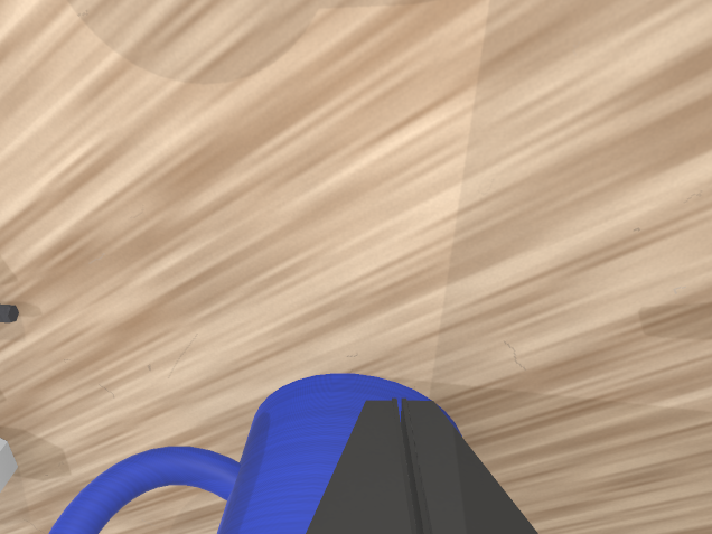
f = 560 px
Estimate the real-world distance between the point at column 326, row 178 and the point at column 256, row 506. 3 inches
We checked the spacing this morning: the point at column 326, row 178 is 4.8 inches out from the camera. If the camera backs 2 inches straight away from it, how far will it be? 6.8 inches
